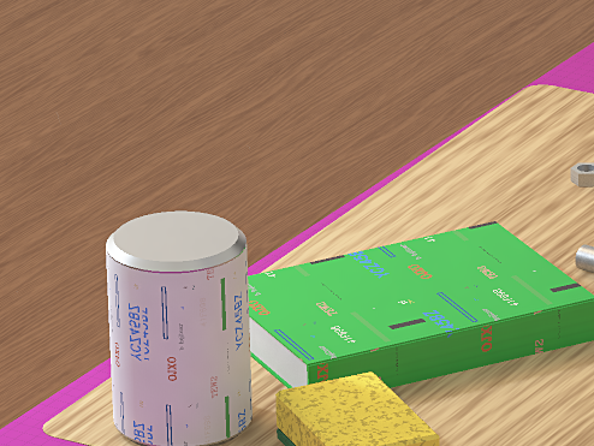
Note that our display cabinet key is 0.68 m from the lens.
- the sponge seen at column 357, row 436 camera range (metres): 3
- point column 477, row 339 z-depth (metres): 3.13
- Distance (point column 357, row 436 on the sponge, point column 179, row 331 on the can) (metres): 0.11
